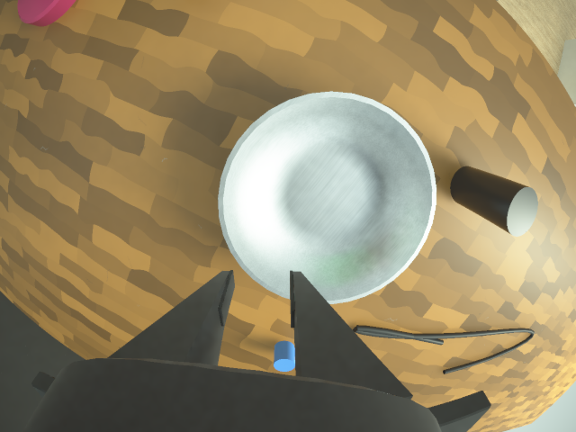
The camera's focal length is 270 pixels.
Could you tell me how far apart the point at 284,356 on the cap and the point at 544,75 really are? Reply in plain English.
Measured in 3D, the distance from the point at 284,356 on the cap to the point at 544,75 is 0.352 metres.
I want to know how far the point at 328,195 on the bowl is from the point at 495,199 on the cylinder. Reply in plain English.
In the real scene, the point at 328,195 on the bowl and the point at 495,199 on the cylinder are separated by 0.109 metres, point to point.
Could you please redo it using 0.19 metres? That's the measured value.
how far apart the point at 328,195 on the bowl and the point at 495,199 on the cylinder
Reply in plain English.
A straight line from the point at 328,195 on the bowl to the point at 495,199 on the cylinder would be 0.19 metres long.
